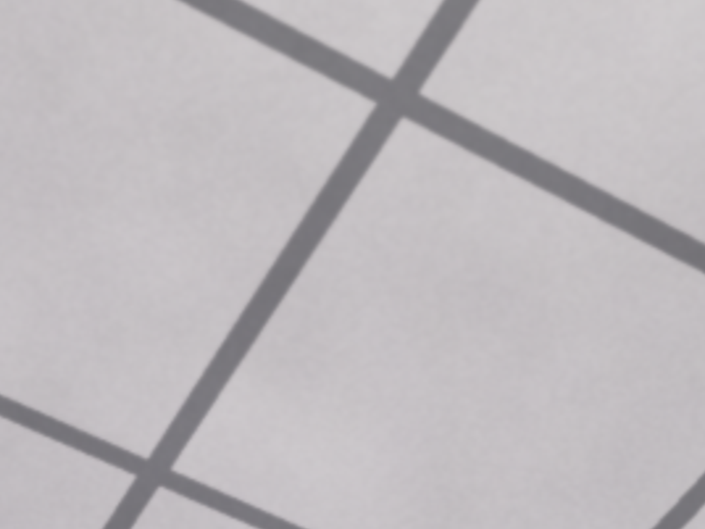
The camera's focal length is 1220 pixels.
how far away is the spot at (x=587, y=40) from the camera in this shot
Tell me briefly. That's 4.3 in.
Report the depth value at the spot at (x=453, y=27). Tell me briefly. About 4.3 in from the camera.
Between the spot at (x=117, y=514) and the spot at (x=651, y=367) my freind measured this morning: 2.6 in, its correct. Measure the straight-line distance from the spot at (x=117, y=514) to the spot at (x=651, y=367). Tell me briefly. 2.6 in
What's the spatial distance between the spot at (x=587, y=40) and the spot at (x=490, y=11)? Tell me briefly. It comes to 0.4 in.
